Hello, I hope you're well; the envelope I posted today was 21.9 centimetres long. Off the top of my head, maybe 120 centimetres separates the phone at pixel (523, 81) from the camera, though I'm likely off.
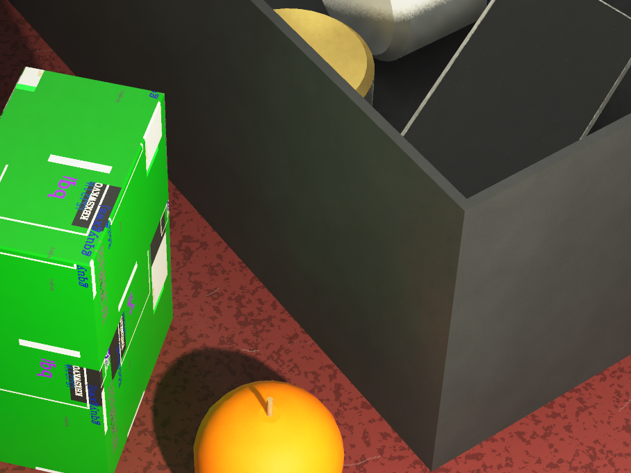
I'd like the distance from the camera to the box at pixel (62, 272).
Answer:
About 75.4 centimetres
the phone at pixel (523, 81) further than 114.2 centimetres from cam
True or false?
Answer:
False
